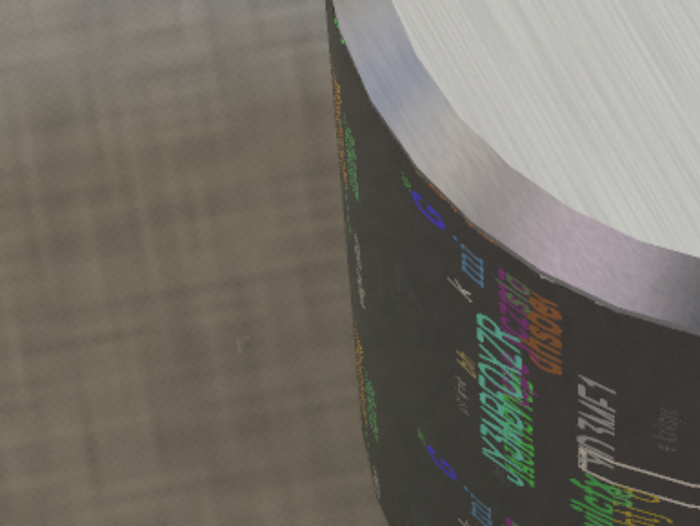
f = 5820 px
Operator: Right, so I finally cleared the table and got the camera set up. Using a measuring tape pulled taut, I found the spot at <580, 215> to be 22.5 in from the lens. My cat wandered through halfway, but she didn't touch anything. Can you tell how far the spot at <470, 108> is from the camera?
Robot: 22.7 in
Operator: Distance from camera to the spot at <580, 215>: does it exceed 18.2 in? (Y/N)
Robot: Y
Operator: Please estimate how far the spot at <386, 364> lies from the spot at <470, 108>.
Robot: 3.1 in
